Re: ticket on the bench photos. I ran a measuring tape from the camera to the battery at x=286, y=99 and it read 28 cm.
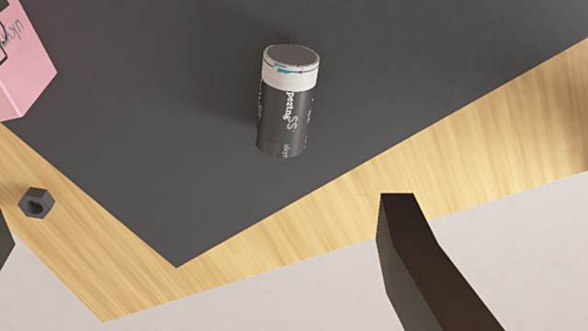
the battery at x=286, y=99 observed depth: 28 cm.
